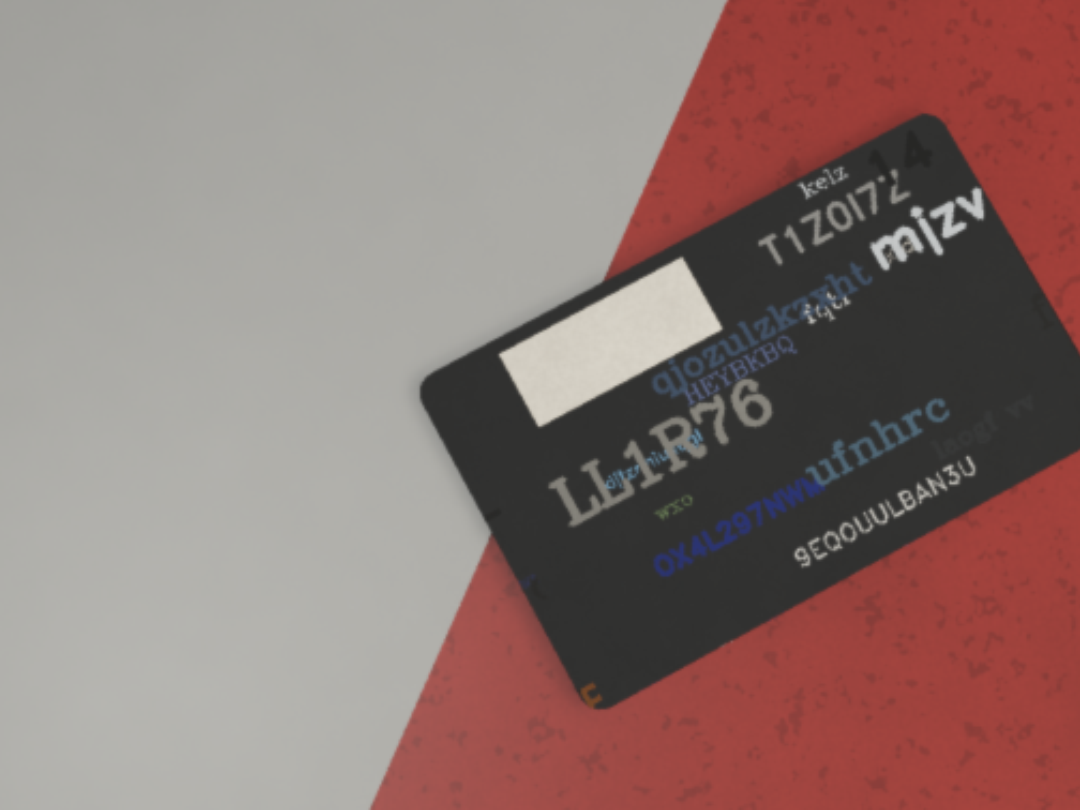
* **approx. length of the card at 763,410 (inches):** 3.4
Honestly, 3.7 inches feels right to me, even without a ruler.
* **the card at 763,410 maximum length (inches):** 3.4
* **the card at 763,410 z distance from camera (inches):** 16.9
